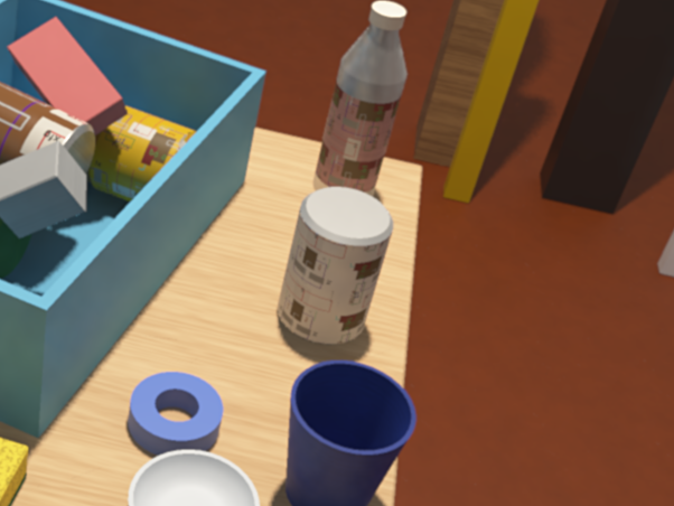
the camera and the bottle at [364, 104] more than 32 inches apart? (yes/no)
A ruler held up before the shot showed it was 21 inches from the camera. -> no
